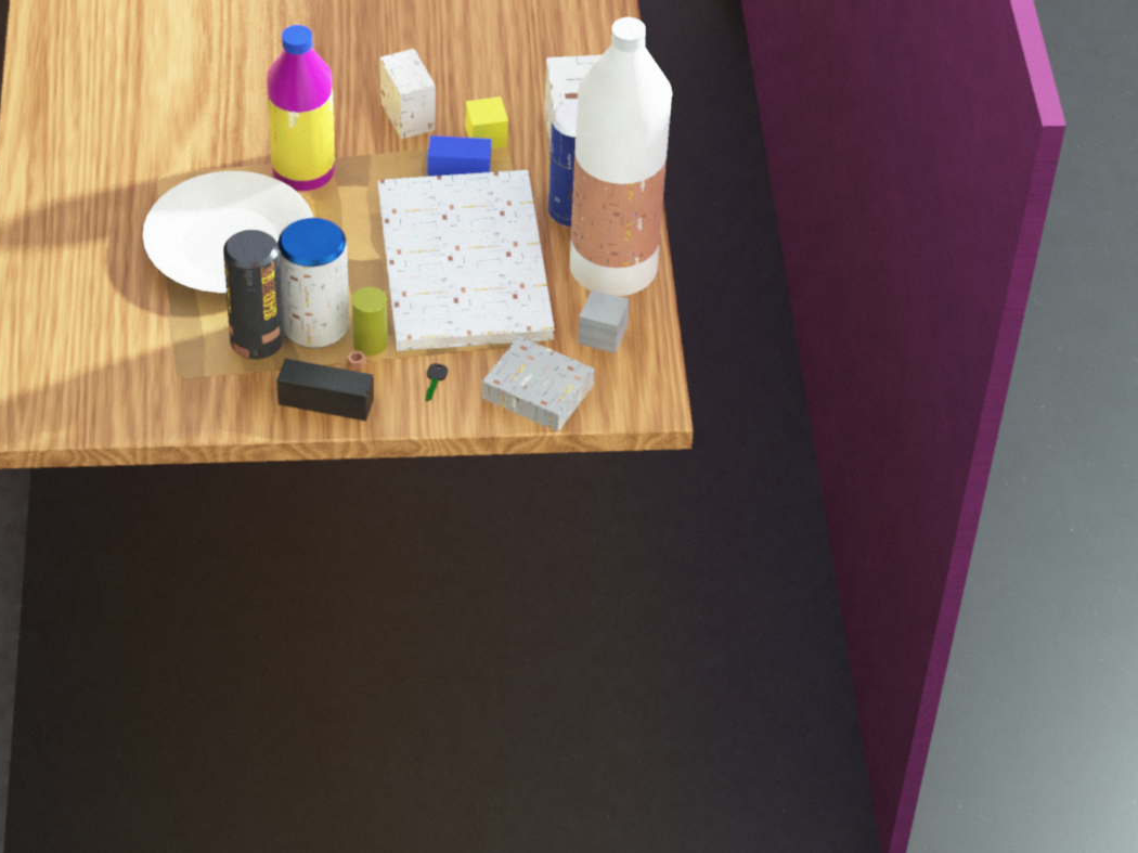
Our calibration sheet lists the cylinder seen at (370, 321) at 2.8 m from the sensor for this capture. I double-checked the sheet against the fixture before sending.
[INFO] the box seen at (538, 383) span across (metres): 0.09
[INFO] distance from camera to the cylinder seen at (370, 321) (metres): 2.8
